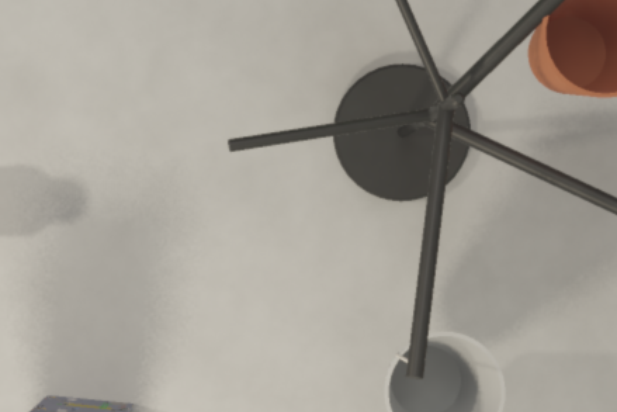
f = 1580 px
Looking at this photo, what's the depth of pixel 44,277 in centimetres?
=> 130.8 centimeters
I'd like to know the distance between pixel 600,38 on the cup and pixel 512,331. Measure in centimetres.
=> 27.9 centimeters
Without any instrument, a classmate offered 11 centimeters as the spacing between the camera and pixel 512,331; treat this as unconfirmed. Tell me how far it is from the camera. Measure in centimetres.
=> 133.2 centimeters
